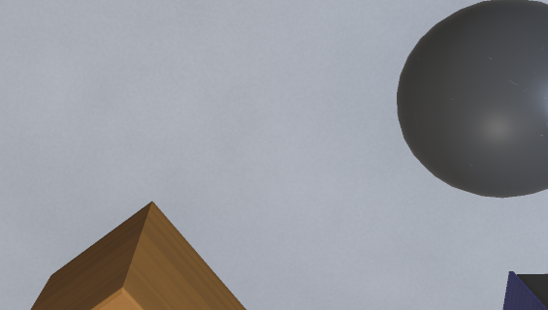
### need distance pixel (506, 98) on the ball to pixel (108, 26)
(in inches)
It comes to 3.6 inches.

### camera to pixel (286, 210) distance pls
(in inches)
Depth: 6.1 inches.

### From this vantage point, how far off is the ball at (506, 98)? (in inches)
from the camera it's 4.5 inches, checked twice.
The camera is 4.5 inches from the ball at (506, 98).

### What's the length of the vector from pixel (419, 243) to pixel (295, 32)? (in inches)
Straight line: 2.9 inches.

